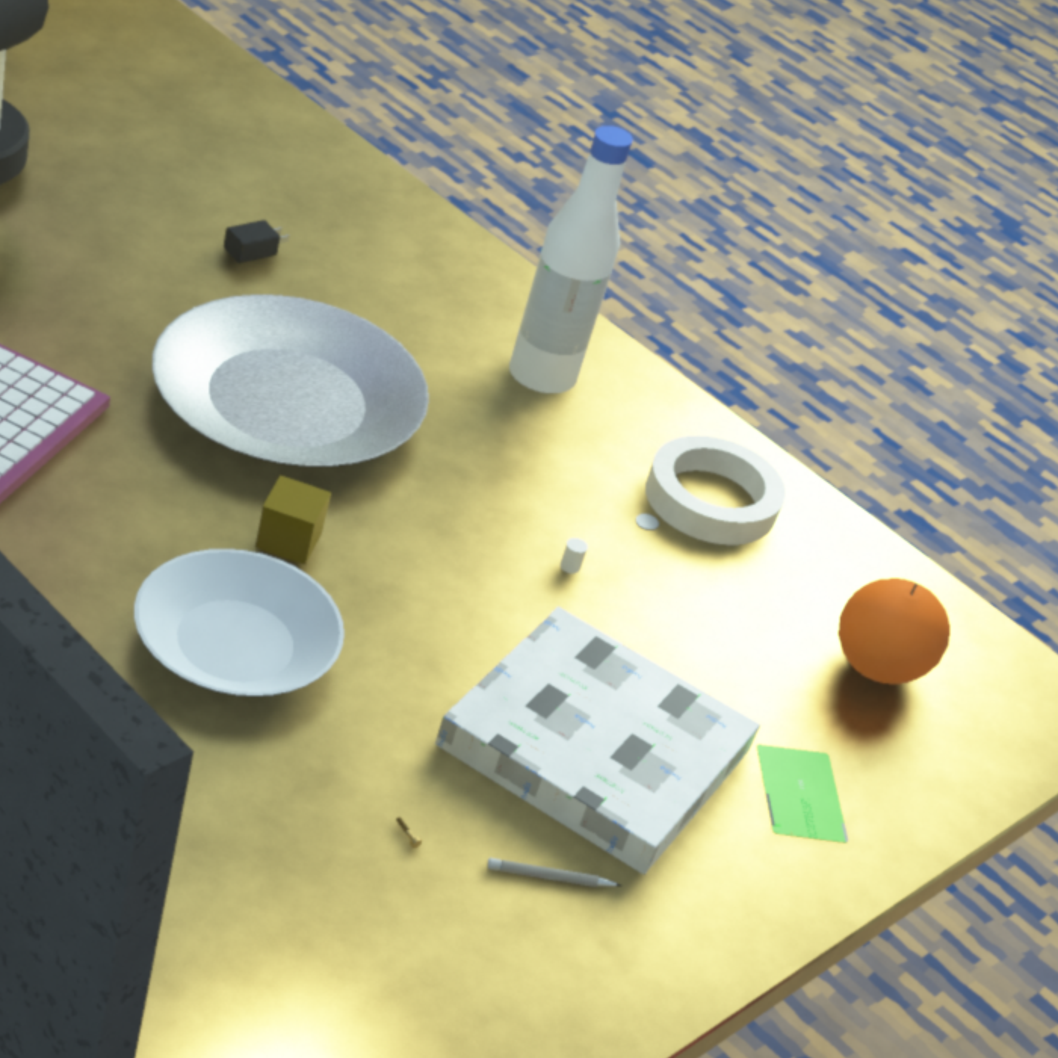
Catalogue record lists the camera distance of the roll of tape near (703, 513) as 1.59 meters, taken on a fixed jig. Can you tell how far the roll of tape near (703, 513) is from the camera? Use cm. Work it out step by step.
Distance from the camera ≈ 159.0 cm (given)
No estimate is needed, so the answer is 159.0 cm.
